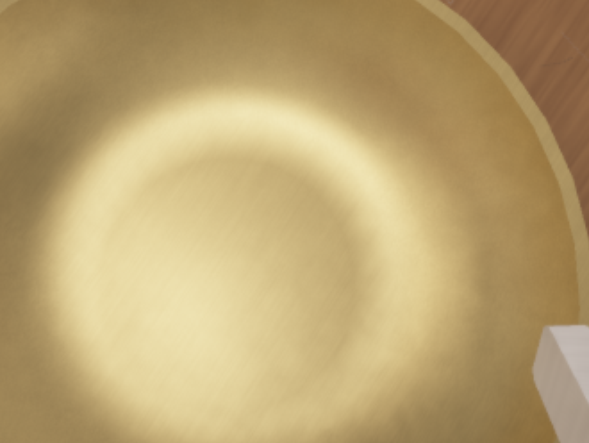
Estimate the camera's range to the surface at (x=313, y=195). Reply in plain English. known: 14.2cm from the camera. 14.2cm.
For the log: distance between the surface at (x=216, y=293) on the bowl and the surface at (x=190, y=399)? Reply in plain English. 2.4cm
